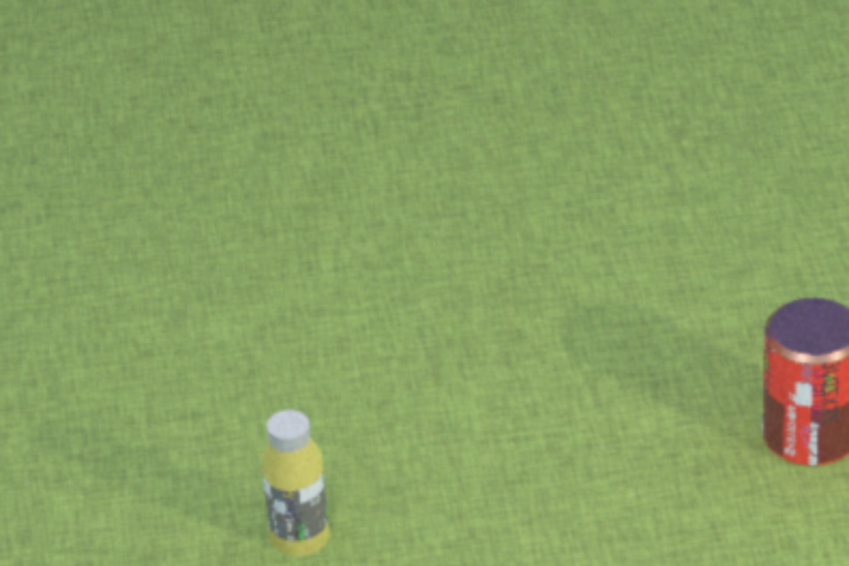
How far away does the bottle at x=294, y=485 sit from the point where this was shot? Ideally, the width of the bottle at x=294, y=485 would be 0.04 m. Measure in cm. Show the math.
True span: about 4.2 cm
Edge pixels: (264, 486), (321, 480)
Span in pixels = sqrt((321 - 264)^2 + (486 - 480)^2) = 57 px
Focal length: about 3650 px
Distance from the camera = focal length * true span / span in pixels = 3650 * 4.2 / 57 = 268.9 cm
